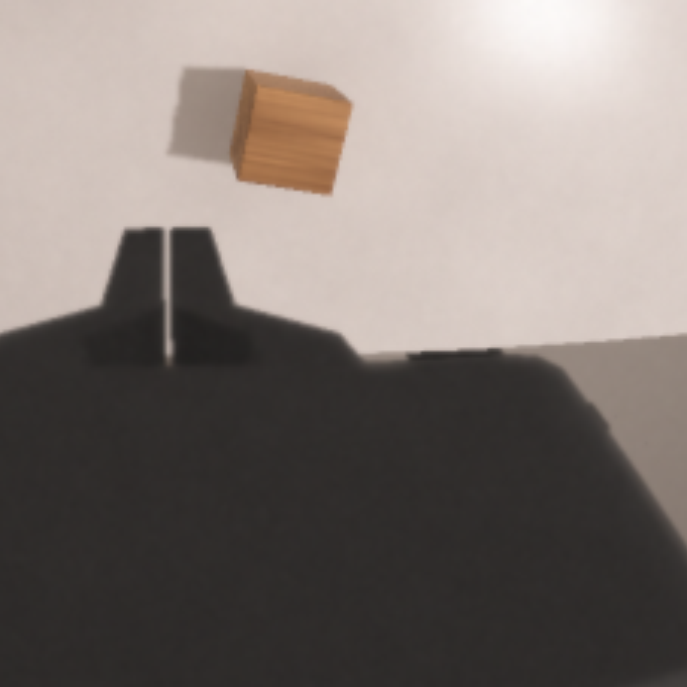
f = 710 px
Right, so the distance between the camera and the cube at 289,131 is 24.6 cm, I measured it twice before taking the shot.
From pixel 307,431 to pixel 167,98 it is 23.5 cm.
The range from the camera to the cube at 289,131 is 24.6 cm.
